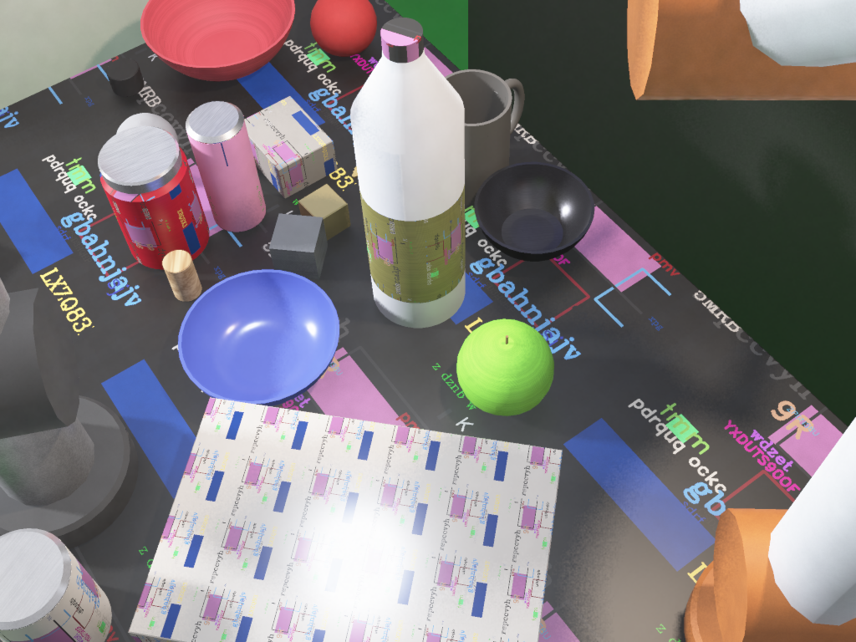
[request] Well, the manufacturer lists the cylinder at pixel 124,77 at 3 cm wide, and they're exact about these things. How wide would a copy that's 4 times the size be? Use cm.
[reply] 12 cm
